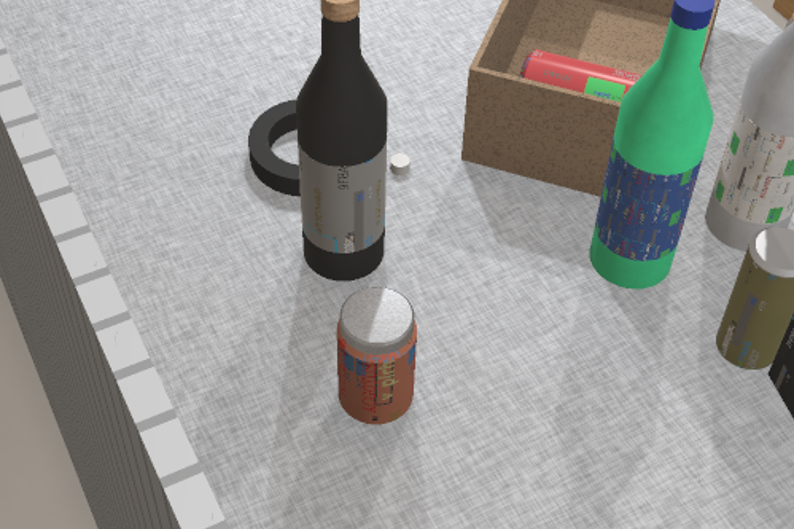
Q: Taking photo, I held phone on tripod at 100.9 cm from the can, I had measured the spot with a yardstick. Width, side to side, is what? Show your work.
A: Depth ≈ 100.9 cm (from the question)
Edges: (734, 285), (793, 310)
Size in pixels = √((793 − 734)² + (310 − 285)²) = 64 px
Focal length ≈ 1240 px
Real size = depth × size in pixels ÷ focal length = 100.9 × 64 ÷ 1240 = 5.2 cm
